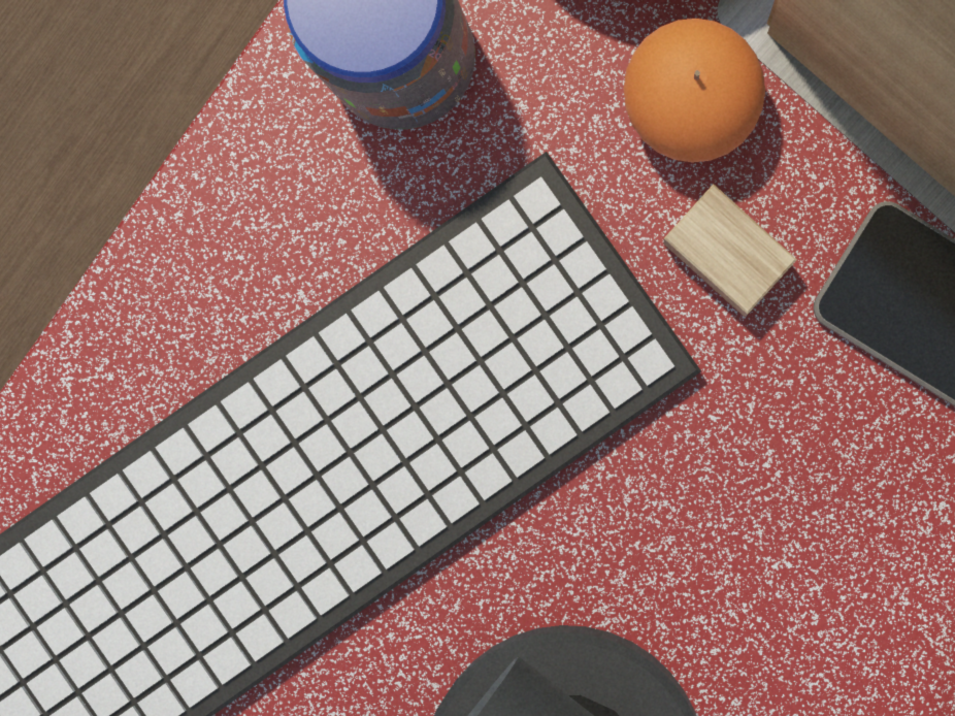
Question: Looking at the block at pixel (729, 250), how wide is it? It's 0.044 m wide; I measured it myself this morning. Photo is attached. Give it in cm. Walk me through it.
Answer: Real span ~ 4.4 cm (given)
No estimate is needed, so the answer is 4.4 cm.
